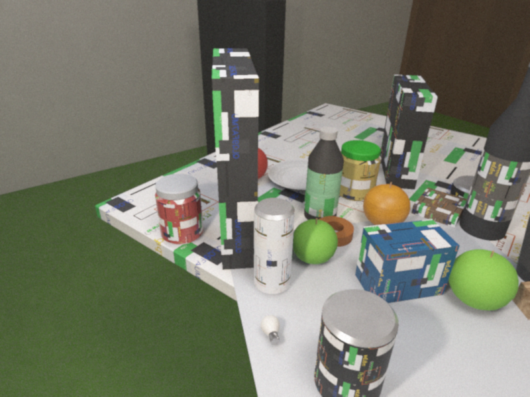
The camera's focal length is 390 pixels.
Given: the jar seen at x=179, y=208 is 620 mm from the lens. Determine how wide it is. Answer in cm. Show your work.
Depth ≈ 62.0 cm (your figure)
Edges: (157, 210), (201, 207)
Span in pixels = √((201 - 157)² + (210 - 207)²) = 44 px
Physical span = depth · span in pixels / focal length = 62.0 · 44 / 390 = 7.0 cm
